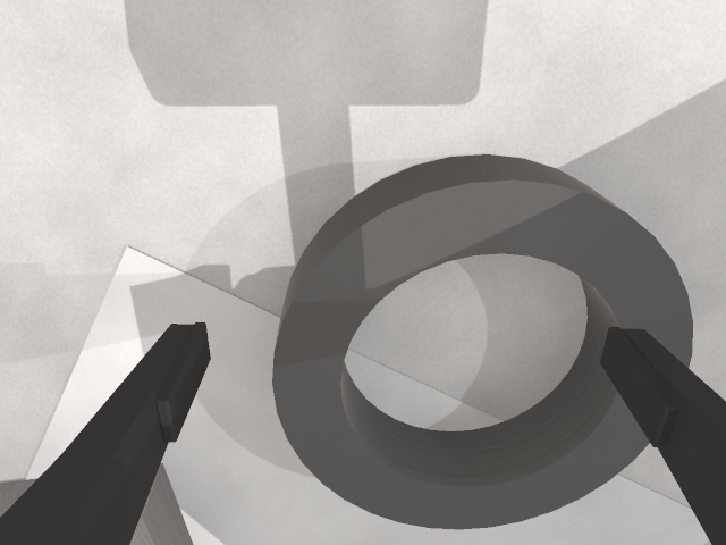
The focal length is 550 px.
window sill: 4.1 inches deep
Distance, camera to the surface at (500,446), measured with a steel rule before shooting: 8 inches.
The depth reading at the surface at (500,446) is 8 inches.
